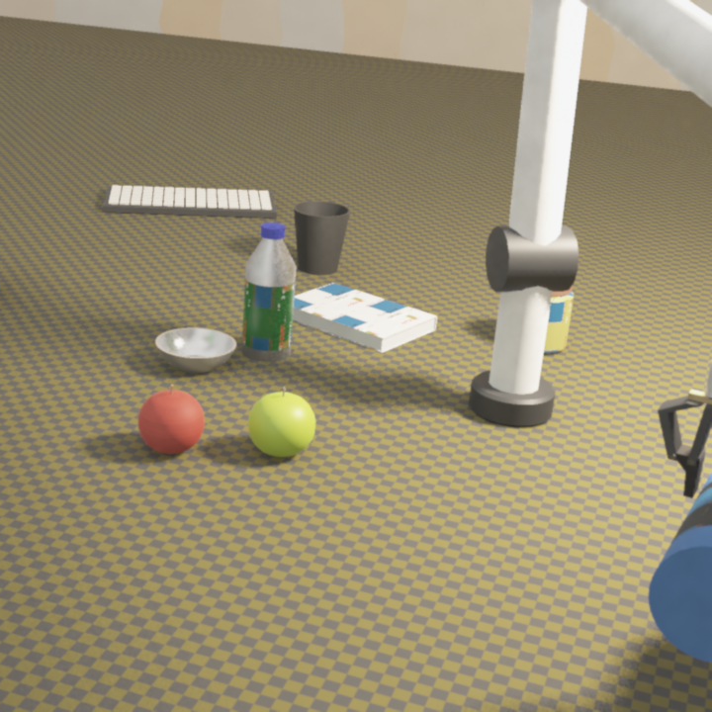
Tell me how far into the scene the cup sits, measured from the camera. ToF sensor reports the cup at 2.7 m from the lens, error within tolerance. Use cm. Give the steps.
Depth = 270.0 cm (given)
There's nothing to calculate: the depth is 270.0 cm.
